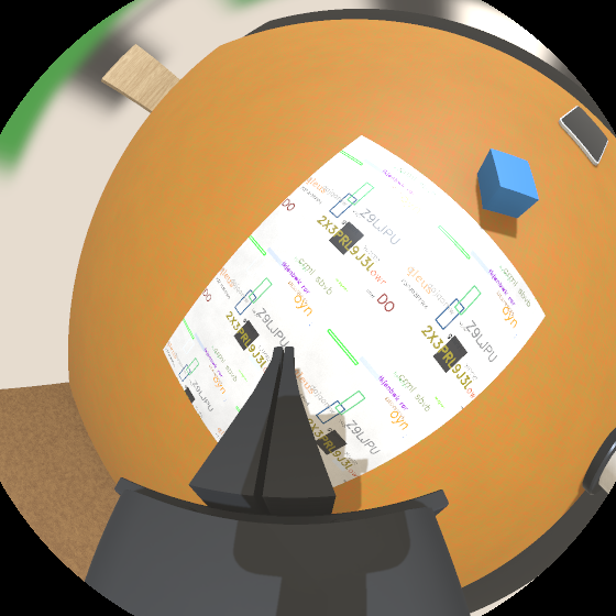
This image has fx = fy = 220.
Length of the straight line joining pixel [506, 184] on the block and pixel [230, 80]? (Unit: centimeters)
43.8cm
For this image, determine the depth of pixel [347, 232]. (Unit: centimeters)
14.9cm
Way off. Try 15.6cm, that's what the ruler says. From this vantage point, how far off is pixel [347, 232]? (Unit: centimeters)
15.6cm
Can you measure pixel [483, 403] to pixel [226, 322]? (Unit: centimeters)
22.4cm
